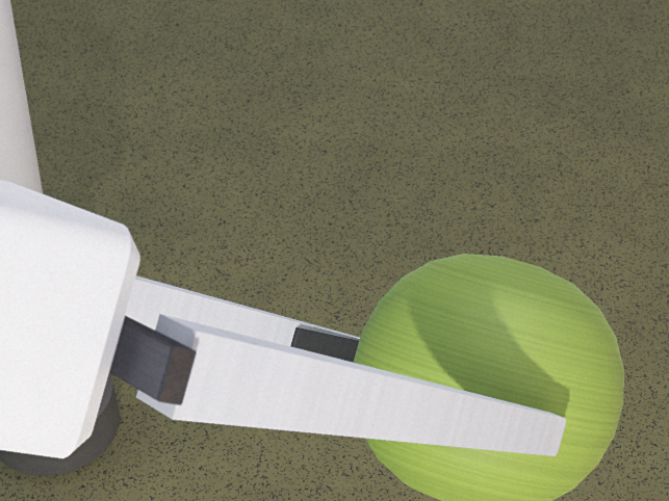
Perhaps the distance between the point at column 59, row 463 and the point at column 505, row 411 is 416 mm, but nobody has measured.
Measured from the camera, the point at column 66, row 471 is 835 mm away.
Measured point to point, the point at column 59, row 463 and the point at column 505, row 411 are 514 mm apart.
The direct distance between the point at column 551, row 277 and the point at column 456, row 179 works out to 614 mm.
